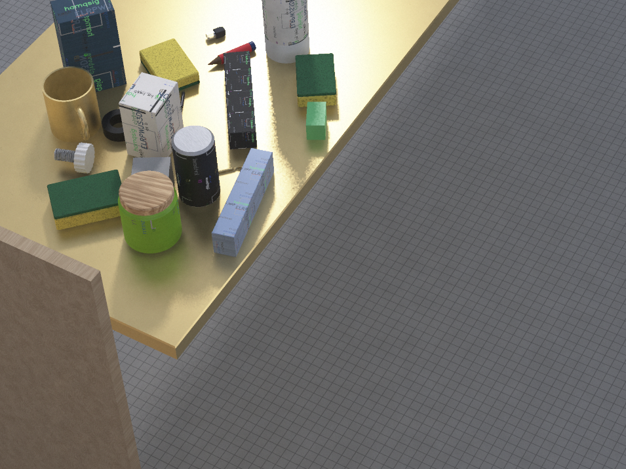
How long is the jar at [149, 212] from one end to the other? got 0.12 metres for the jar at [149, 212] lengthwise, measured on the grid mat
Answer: 0.12 metres
